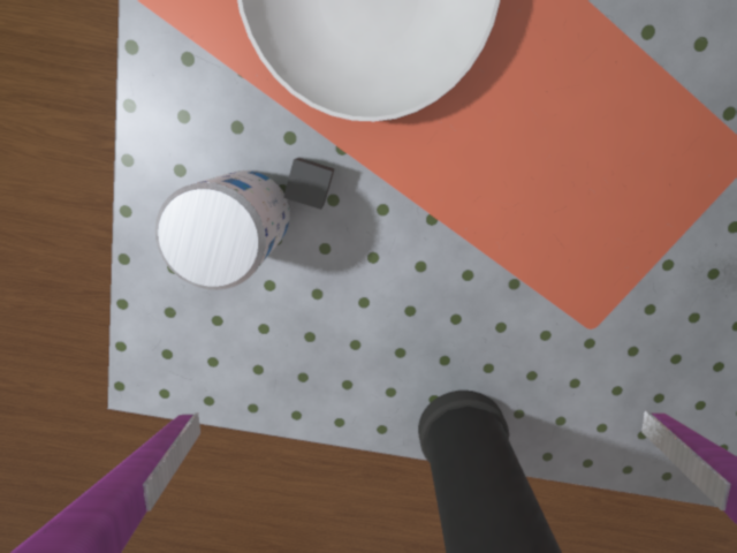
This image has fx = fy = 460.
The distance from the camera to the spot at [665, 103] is 0.38 metres.
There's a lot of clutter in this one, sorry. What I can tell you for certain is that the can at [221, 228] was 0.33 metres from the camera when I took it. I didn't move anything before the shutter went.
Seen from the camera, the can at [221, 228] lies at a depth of 0.33 metres.
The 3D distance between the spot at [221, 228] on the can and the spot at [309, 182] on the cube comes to 0.1 metres.
